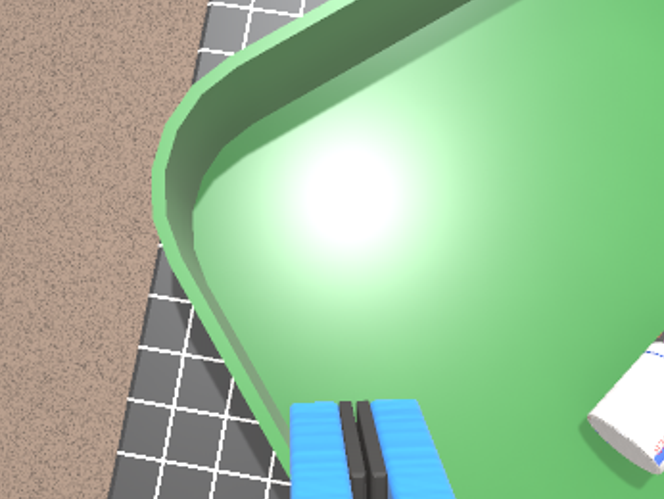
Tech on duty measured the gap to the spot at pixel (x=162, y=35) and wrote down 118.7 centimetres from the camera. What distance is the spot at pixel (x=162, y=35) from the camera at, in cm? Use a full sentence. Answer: The camera sees the spot at pixel (x=162, y=35) at a depth of 118.7 cm.
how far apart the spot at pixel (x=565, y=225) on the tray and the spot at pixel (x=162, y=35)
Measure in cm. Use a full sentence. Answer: Going straight from the spot at pixel (x=565, y=225) on the tray to the spot at pixel (x=162, y=35) covers 102.6 cm.
